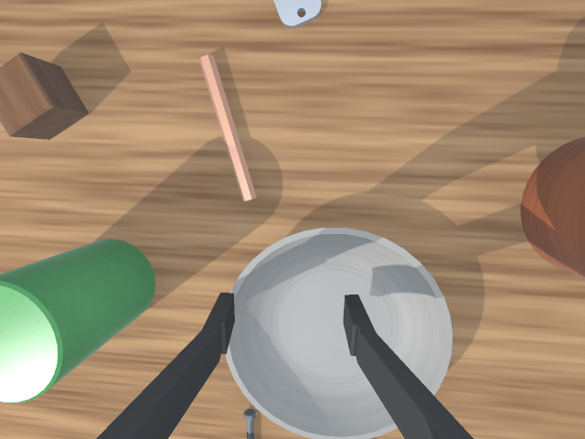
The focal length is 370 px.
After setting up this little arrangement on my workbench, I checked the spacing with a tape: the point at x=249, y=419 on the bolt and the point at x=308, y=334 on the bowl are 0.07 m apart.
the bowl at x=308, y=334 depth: 0.23 m.
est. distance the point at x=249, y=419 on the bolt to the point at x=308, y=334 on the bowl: 0.07 m.
